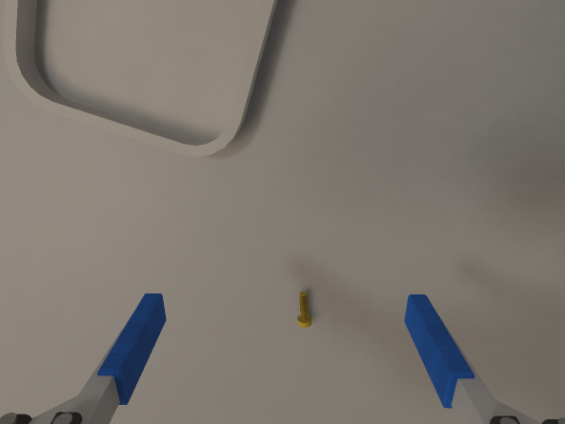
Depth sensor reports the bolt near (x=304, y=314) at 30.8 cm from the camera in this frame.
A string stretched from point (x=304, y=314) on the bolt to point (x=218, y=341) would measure 8.7 cm.
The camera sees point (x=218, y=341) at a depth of 33.2 cm.
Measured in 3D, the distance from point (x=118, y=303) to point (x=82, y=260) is 4.9 cm.
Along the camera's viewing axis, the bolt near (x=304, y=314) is 30.8 cm out.
